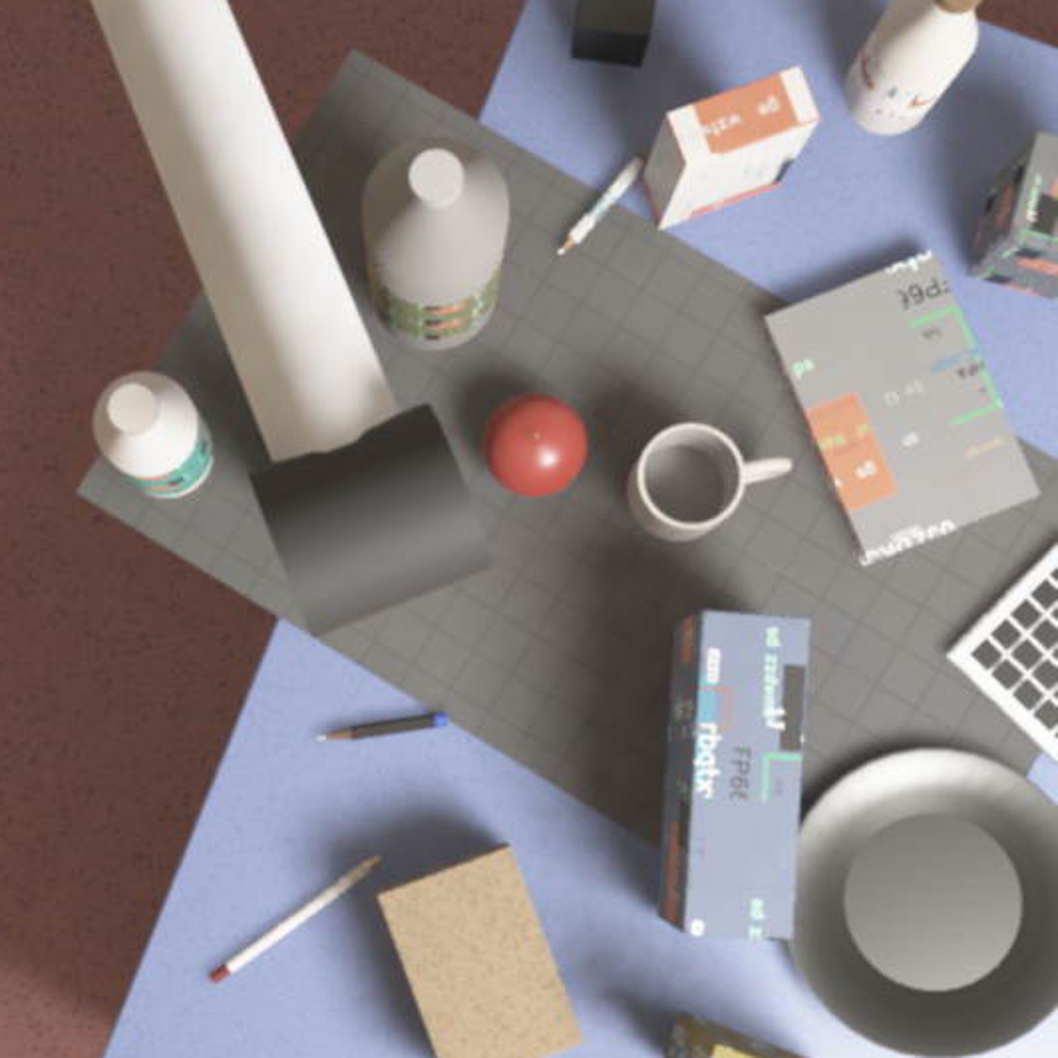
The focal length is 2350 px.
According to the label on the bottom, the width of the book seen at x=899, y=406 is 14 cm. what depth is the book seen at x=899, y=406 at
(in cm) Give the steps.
Real size = 14.0 cm (from the question)
Edge pixels: (811, 444), (985, 370)
Apparent size = √((985 - 811)² + (444 - 370)²) = 189 px
Distance = focal length × real size / apparent size = 2350 × 14.0 / 189 = 174.1 cm
